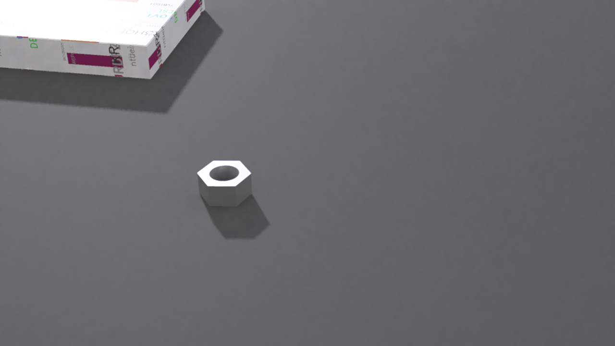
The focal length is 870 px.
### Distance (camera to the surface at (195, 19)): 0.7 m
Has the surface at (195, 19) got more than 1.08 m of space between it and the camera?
no

